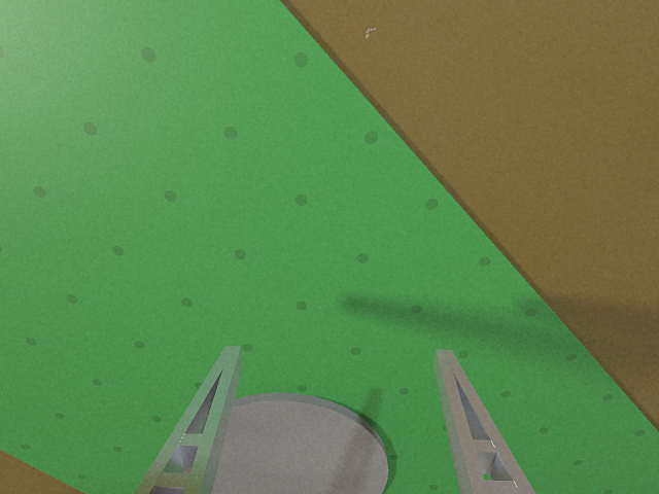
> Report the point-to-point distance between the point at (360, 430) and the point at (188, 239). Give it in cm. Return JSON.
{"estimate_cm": 10}
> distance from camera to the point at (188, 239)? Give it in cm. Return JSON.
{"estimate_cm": 14.3}
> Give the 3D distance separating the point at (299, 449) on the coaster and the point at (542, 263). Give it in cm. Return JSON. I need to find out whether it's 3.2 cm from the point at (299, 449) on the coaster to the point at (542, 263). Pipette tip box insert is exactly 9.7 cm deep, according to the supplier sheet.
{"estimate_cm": 11.8}
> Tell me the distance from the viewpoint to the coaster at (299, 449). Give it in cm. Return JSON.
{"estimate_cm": 18.5}
